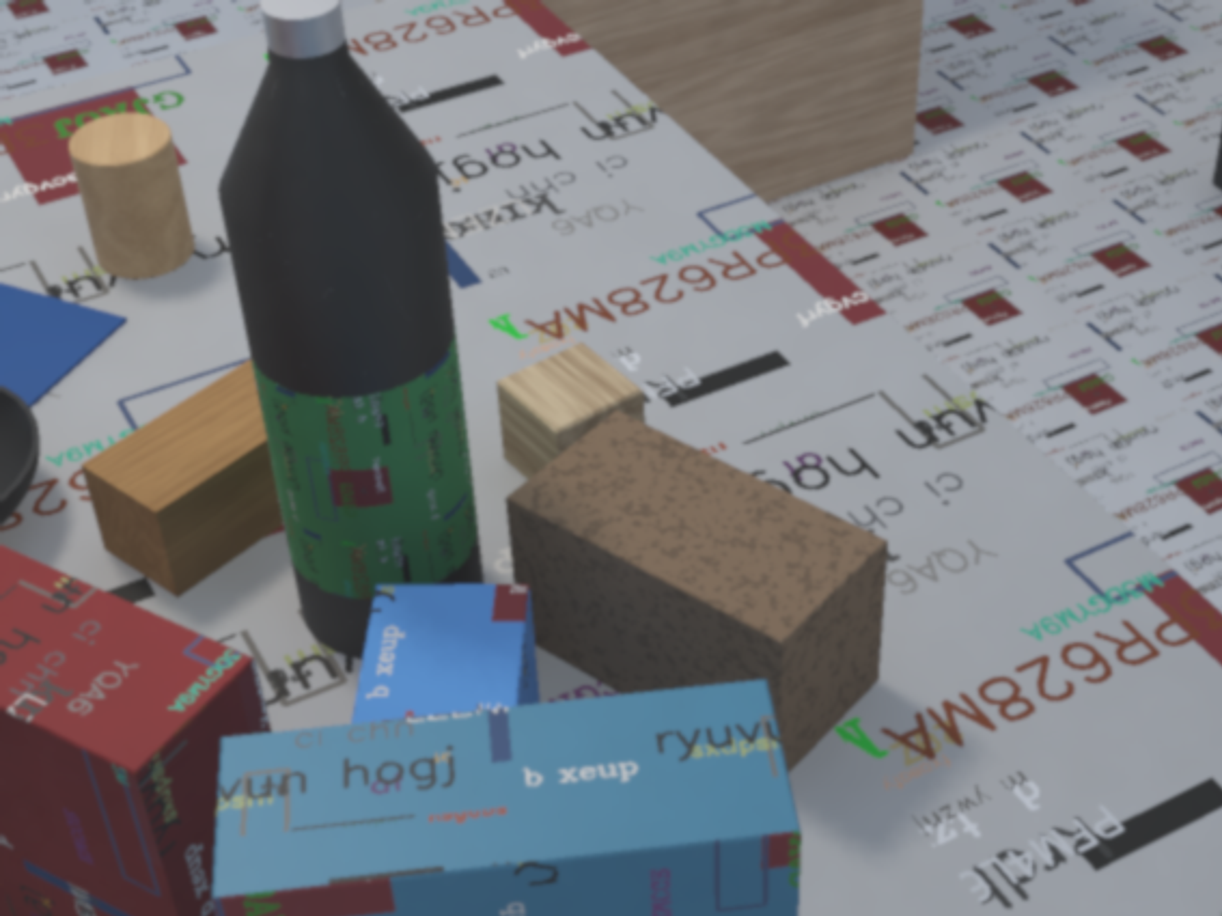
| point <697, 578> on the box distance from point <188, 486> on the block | 10.3 in |
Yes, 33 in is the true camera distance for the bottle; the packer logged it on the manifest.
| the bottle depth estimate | 33 in |
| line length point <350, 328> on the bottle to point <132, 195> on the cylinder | 15.9 in |
